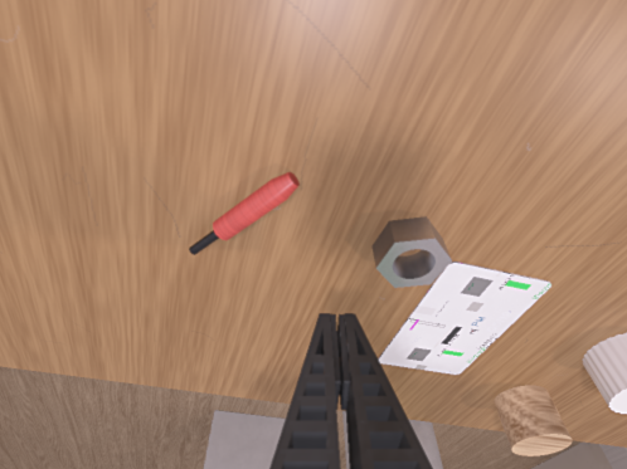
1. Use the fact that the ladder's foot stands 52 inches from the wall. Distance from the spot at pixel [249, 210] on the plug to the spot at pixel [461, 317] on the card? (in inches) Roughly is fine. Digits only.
5
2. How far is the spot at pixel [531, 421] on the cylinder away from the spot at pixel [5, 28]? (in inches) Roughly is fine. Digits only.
12
